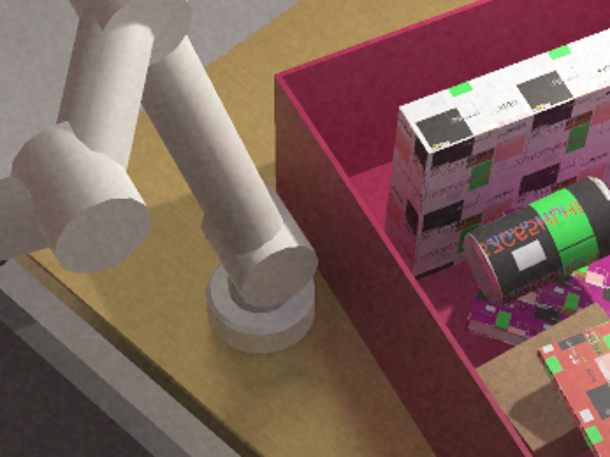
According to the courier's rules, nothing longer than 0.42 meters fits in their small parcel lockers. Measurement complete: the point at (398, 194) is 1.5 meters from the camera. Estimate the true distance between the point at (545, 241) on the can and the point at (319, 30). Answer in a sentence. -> From the point at (545, 241) on the can to the point at (319, 30) it is 0.34 meters.
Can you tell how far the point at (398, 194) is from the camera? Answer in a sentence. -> The camera depth at the point at (398, 194) is 1.5 meters.
